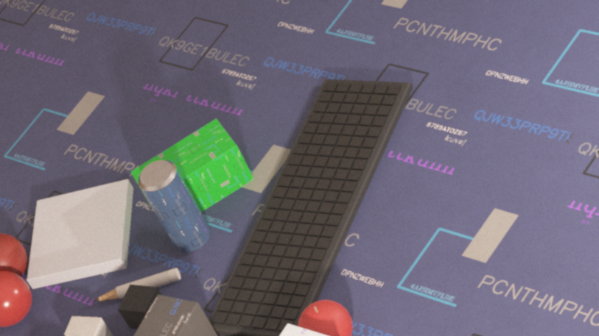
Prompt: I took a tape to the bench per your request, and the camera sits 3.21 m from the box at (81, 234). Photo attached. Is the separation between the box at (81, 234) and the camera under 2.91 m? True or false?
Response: False

